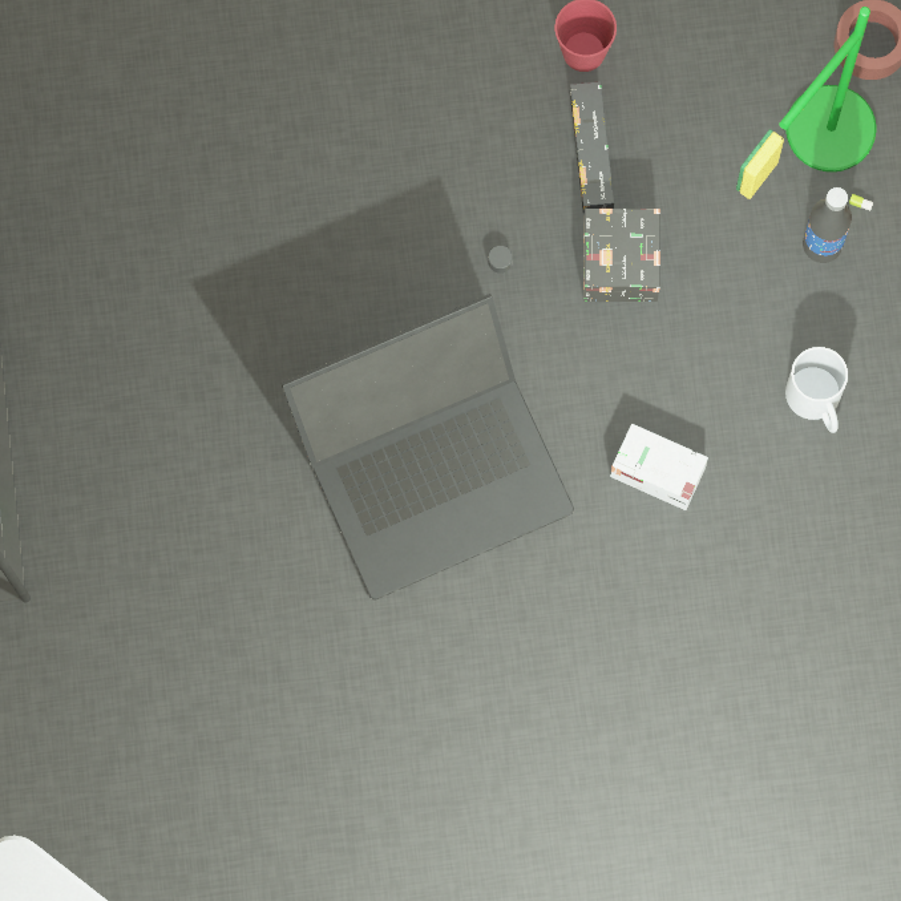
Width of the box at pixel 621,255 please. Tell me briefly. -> Maybe 0.11 metres.
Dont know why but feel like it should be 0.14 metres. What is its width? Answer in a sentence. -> That'd be about 0.11 metres.
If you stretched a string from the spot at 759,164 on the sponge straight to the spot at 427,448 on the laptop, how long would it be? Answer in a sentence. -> That's roughly 0.68 metres.
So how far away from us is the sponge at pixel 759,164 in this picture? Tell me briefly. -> About 4.92 metres.
